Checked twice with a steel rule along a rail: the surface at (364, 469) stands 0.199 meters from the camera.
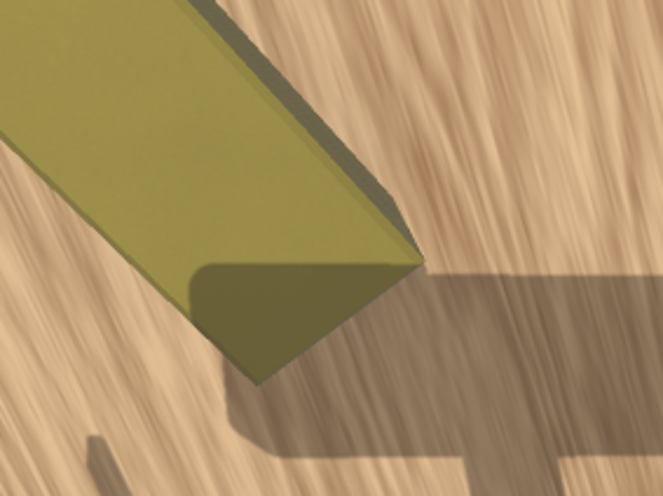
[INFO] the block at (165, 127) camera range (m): 0.148
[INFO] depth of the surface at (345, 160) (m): 0.163
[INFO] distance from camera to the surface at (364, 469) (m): 0.199
